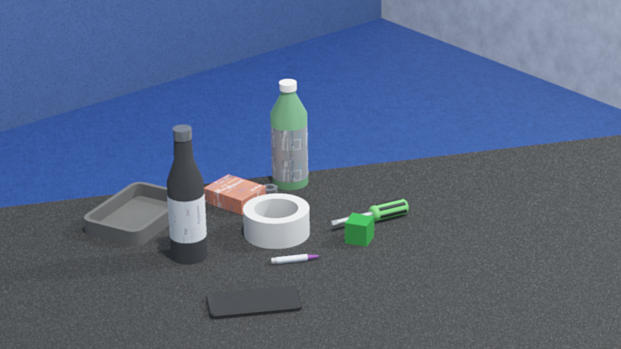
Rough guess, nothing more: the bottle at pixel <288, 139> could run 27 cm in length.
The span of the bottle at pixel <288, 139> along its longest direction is 20 cm.
